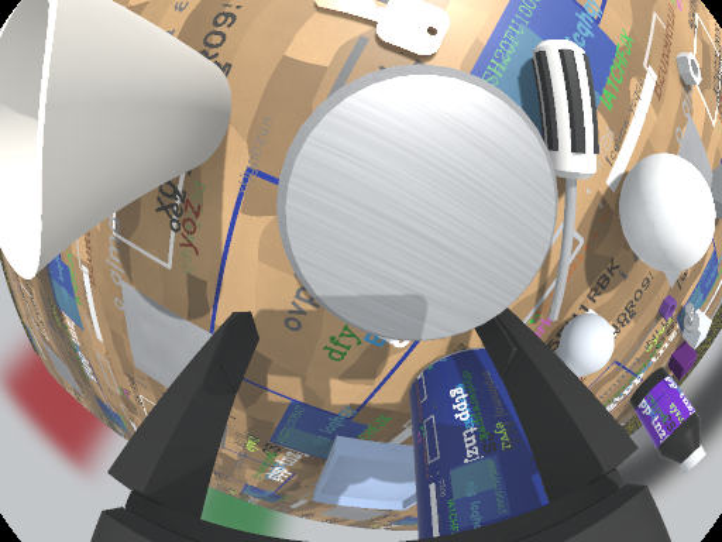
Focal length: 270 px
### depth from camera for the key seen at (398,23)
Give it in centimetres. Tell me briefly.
6.6 centimeters.

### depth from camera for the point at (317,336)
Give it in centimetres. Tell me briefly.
Depth: 13.2 centimeters.

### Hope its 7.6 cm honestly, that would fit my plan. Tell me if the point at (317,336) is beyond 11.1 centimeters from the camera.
Yes

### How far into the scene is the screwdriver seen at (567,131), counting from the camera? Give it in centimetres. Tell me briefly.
Estimated at 6.5 centimeters.

